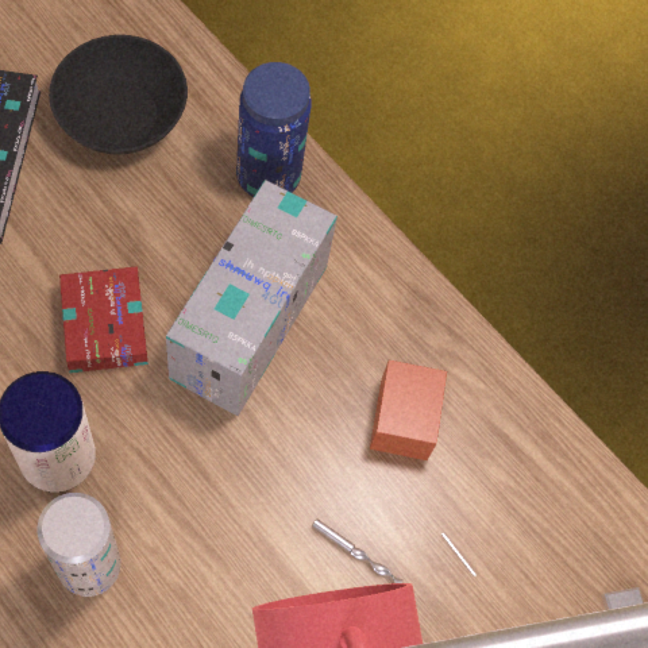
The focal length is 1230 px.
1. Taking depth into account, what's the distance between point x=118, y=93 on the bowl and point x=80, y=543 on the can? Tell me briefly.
Between point x=118, y=93 on the bowl and point x=80, y=543 on the can, the distance is 19.3 inches.
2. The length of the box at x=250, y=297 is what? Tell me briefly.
Along its longest axis, the box at x=250, y=297 measures 7.5 inches.
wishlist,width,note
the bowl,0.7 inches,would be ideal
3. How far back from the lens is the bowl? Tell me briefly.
The depth of the bowl is 47 inches.
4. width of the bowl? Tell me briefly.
The width of the bowl is 4.9 inches.
